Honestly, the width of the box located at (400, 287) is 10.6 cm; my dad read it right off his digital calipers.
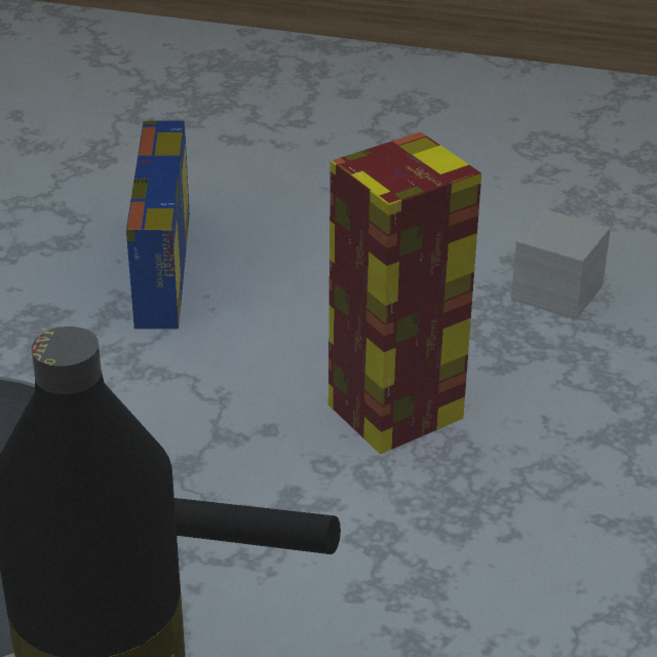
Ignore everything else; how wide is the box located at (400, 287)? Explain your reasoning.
True size: about 10.6 cm, as given
There's nothing to calculate: the width is 10.6 cm.
